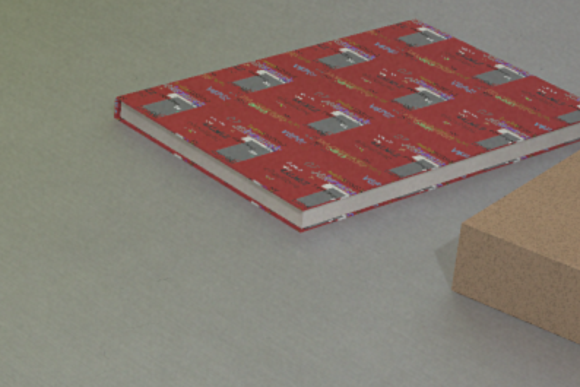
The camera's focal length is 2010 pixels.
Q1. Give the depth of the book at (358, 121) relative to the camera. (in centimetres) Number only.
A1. 96.1

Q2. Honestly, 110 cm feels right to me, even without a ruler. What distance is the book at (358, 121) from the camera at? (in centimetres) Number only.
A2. 96.1

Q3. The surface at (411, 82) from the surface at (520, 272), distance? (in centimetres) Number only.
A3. 20.9

